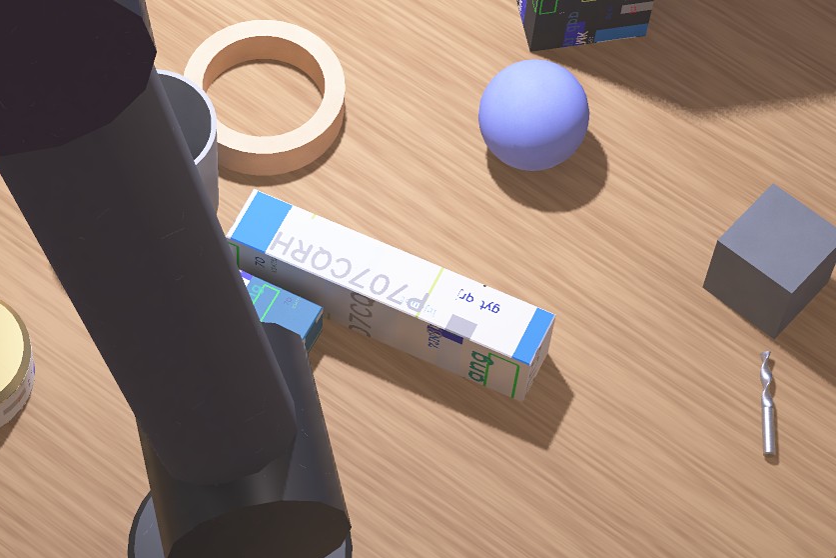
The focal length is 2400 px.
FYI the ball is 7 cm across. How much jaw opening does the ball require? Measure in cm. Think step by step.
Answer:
Actual size ~ 7.0 cm (from the question)
There's nothing to calculate: the width is 7.0 cm.
